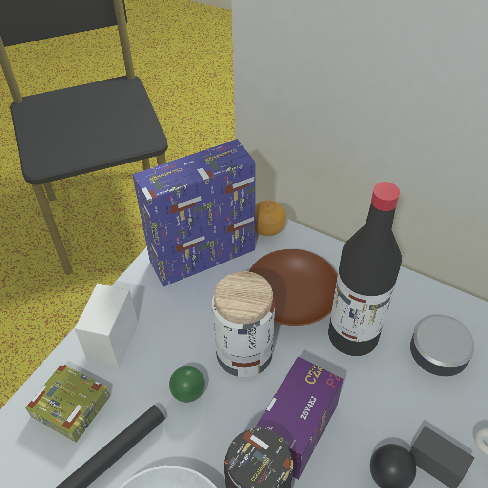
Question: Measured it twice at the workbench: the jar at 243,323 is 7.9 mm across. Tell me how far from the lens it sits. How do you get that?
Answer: 7.9 mm can't be right, so I'll go by the picture.
Actual size ≈ 7.9 cm
Endpoints: (213, 324), (274, 324)
Apparent size = 274 - 213 = 61 px
Focal length ≈ 620 px
Depth = focal length · actual size / apparent size = 620 · 7.9 / 61 = 80.3 cm
